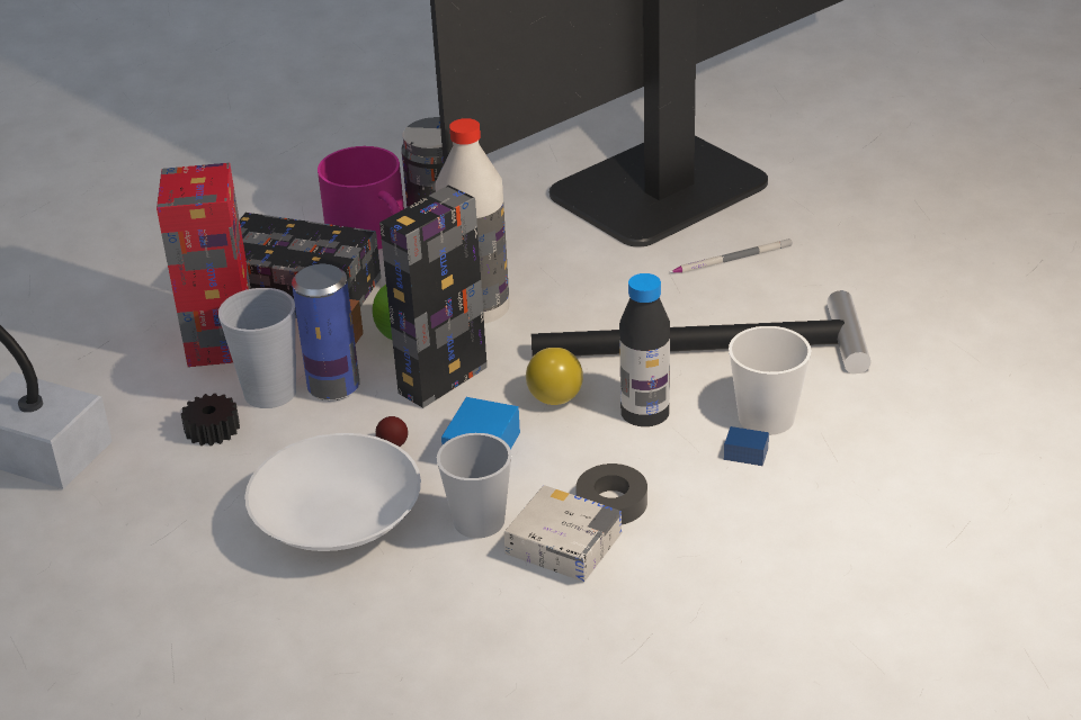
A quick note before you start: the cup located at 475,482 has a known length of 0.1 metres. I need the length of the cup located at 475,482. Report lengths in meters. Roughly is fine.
0.1 metres
